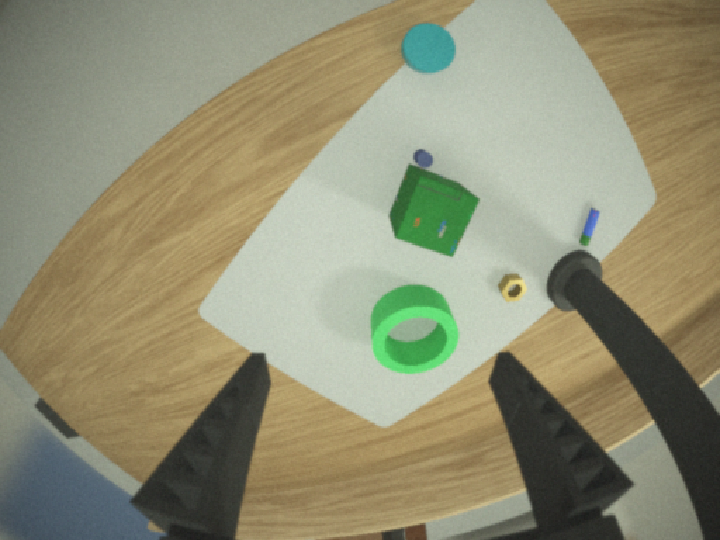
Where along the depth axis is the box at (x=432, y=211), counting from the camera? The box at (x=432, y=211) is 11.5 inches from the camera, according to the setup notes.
11.5 inches.

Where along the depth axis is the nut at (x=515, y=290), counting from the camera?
Approx. 16.1 inches.

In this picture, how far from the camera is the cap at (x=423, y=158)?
Approx. 12.3 inches.

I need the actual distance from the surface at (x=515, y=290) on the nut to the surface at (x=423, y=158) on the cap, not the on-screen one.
Approx. 8.8 inches.

